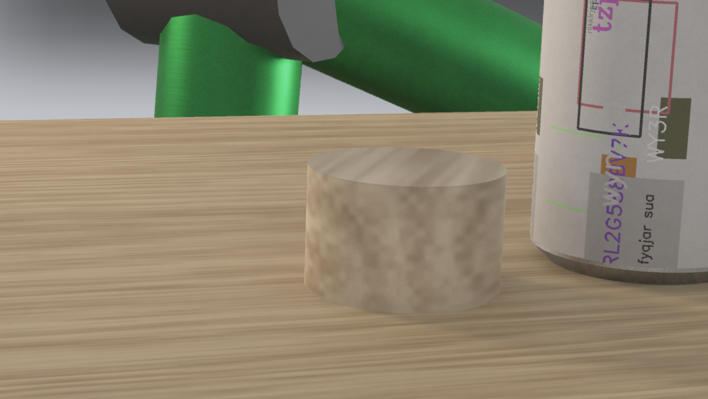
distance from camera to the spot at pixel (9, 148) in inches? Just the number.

18.8

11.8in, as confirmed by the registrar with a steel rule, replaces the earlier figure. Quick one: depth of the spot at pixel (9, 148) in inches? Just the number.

11.8

